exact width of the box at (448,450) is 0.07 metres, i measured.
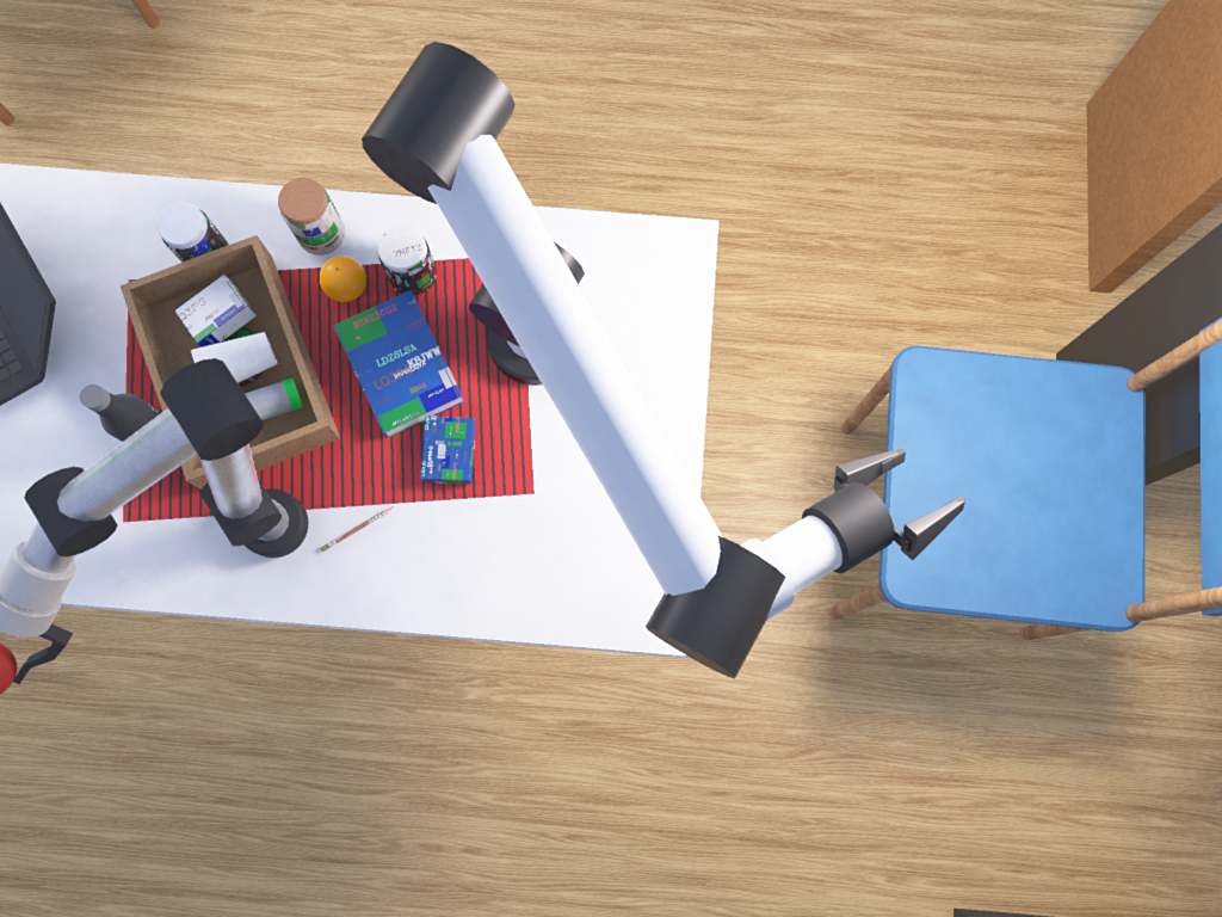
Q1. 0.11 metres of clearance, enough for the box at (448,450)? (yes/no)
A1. Yes

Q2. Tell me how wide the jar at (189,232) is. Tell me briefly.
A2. 0.07 metres wide.

